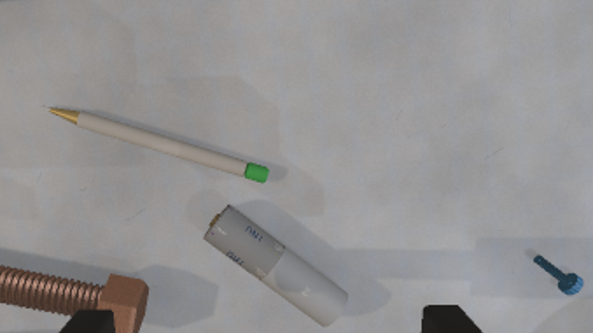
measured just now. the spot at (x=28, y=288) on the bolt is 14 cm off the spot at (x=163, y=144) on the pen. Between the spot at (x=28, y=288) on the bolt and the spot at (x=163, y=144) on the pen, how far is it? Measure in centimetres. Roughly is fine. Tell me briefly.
14 cm, going by the figure you gave.
